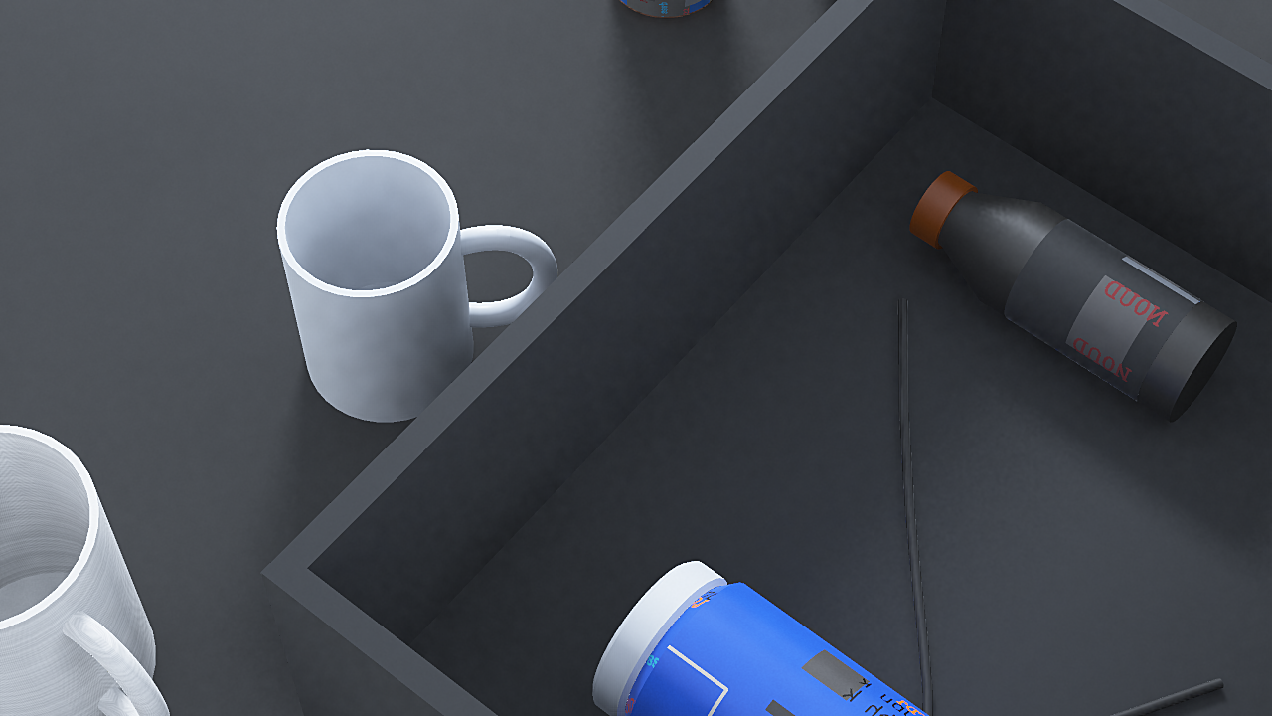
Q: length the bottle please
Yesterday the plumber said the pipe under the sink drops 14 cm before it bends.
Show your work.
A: Depth ~ 96.1 cm
Endpoints: (923, 196), (1210, 376)
Apparent size = sqrt((1210 - 923)**2 + (376 - 196)**2) = 339 px
Focal length ~ 2380 px
True size = depth * apparent size / focal length = 96.1 * 339 / 2380 = 13.7 cm
